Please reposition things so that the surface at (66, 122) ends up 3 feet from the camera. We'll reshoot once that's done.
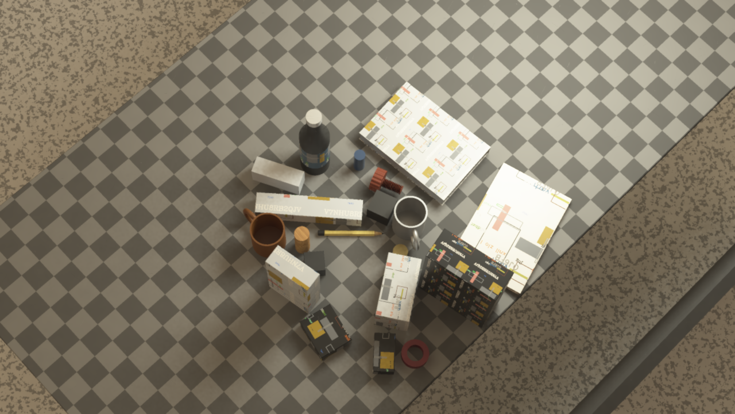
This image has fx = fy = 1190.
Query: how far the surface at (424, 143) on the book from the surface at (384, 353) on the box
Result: About 1.4 feet.
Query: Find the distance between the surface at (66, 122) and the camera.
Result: About 10.4 feet.
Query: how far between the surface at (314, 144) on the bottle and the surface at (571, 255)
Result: About 3.5 feet.
